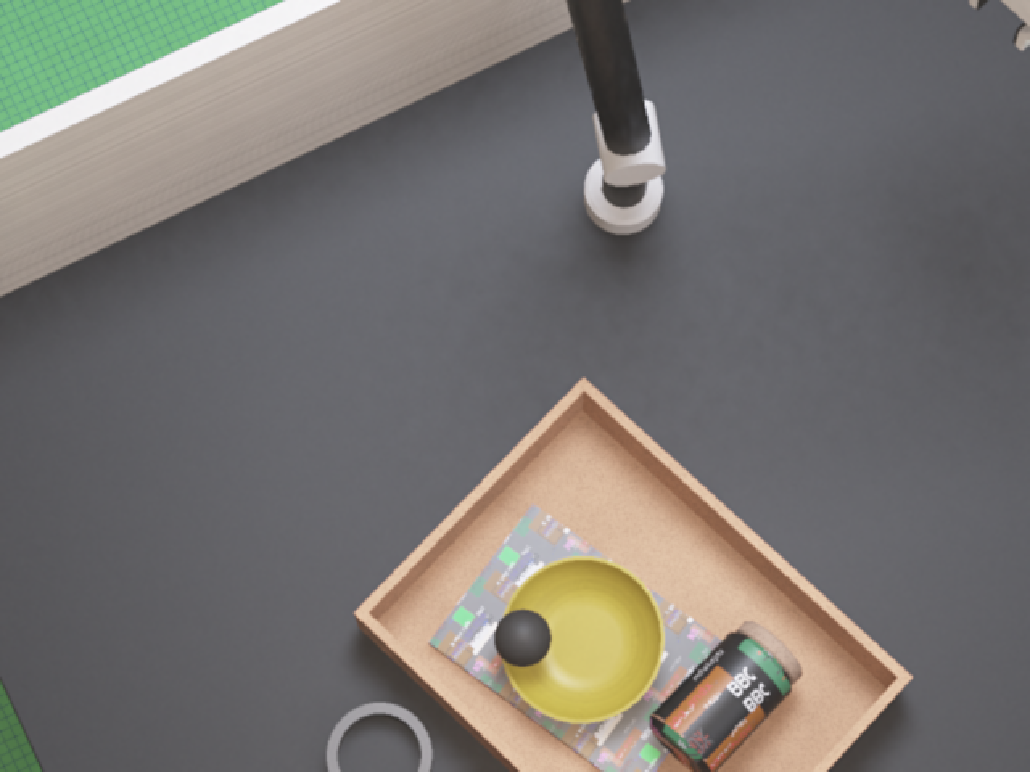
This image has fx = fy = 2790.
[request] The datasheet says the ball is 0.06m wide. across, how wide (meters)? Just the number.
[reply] 0.06
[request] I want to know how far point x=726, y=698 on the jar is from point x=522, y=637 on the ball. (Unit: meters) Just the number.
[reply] 0.23
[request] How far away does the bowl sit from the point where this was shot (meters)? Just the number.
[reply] 3.04
